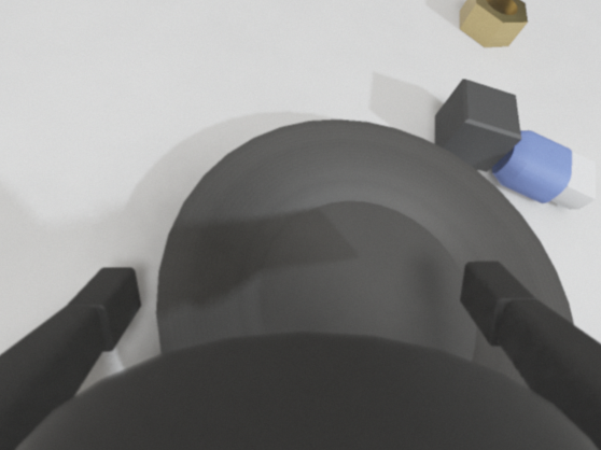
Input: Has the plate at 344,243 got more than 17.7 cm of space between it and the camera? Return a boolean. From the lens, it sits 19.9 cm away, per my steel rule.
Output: True
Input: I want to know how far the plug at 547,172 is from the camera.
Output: Approx. 22.7 cm.
